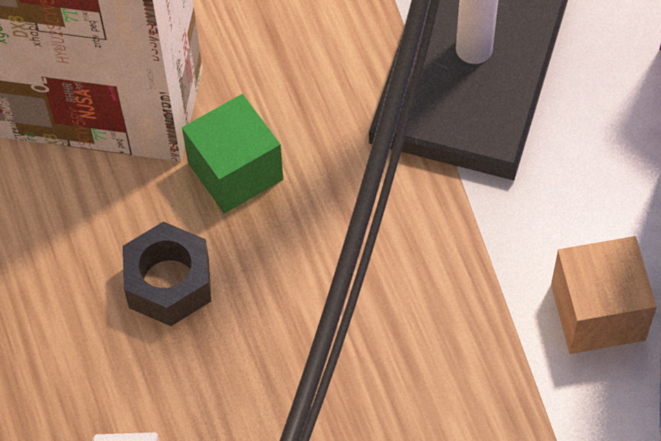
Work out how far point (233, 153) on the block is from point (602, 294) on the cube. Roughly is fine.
~0.18 metres.

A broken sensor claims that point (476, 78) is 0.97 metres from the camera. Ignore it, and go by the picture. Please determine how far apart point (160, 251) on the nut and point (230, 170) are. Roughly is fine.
~0.05 metres.

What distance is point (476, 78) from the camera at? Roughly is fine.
~0.9 metres.

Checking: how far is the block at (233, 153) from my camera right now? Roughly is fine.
~0.86 metres.

